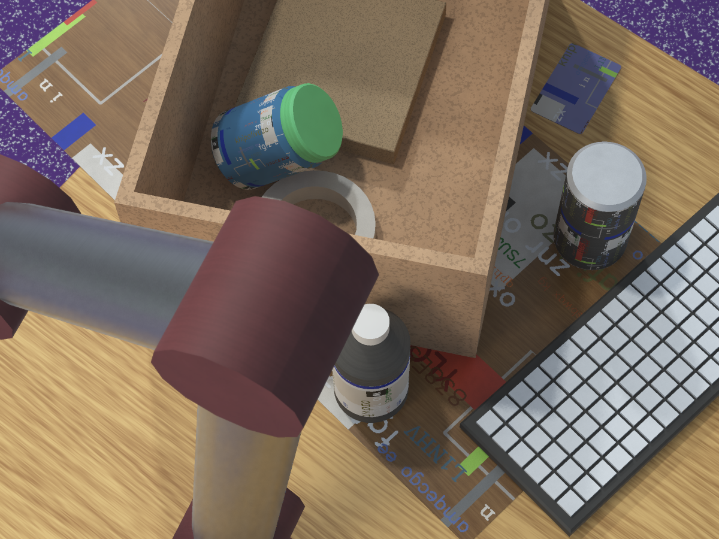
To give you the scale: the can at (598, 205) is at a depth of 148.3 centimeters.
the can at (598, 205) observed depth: 148.3 centimeters.
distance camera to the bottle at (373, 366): 143 centimeters.
